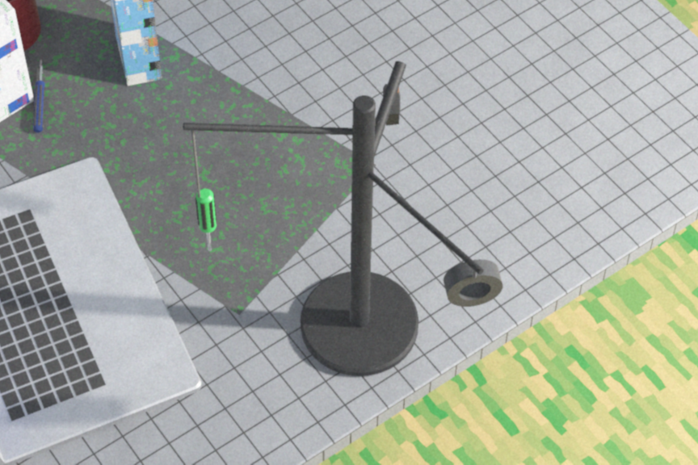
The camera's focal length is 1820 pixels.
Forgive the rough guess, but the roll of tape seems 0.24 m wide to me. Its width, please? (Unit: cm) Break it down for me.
Depth ≈ 178.4 cm
Edges: (446, 289), (500, 276)
Apparent span = √((500 - 446)² + (289 - 276)²) = 56 px
Real span = depth · apparent span / focal length = 178.4 · 56 / 1820 = 5.5 cm
